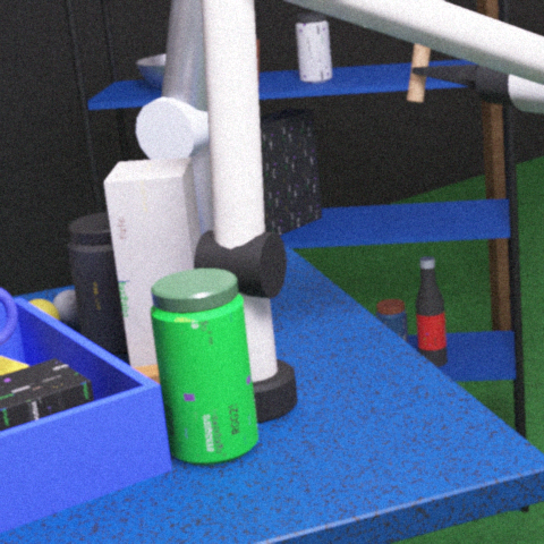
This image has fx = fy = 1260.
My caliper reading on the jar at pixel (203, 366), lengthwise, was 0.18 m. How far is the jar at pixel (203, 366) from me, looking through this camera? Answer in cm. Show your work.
Real size = 18.0 cm, as given
Endpoints: (191, 270), (217, 464)
Apparent size = √((217 − 191)² + (464 − 270)²) = 196 px
Distance from the camera = focal length × real size ÷ apparent size = 1260 × 18.0 ÷ 196 = 115.7 cm
